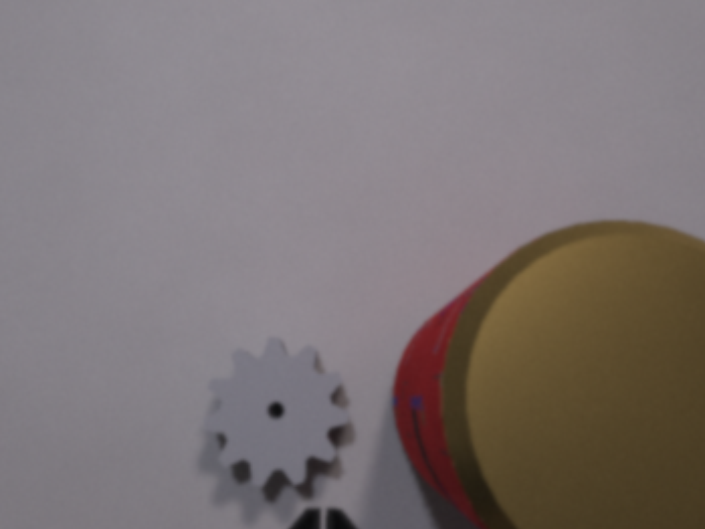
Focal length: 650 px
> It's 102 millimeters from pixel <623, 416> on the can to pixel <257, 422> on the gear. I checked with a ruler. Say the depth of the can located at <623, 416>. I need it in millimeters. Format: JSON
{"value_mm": 107}
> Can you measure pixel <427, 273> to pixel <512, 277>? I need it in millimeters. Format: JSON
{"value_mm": 96}
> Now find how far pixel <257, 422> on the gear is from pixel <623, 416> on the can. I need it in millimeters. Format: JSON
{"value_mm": 102}
